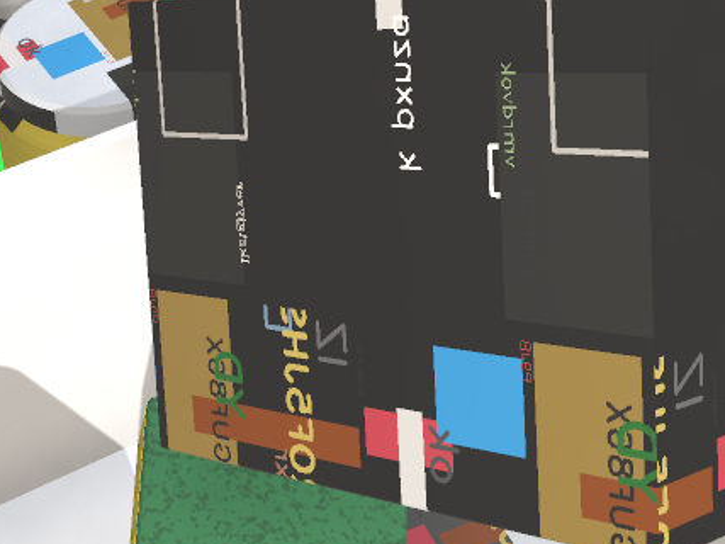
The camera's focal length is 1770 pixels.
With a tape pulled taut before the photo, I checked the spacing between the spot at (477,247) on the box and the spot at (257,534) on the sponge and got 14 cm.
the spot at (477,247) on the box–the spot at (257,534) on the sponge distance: 14 cm
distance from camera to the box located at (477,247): 39 cm
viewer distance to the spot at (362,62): 40 cm
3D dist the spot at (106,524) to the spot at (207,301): 13 cm
